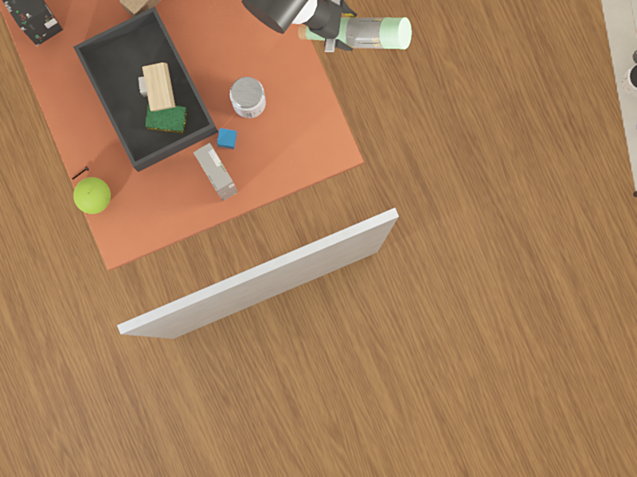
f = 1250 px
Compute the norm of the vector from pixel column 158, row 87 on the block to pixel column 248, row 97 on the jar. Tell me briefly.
They're about 0.2 m apart.

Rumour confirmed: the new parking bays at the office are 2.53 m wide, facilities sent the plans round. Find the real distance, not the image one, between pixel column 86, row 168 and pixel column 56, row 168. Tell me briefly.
0.89 m

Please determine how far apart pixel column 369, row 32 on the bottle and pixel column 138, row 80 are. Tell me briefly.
The distance is about 0.59 m.

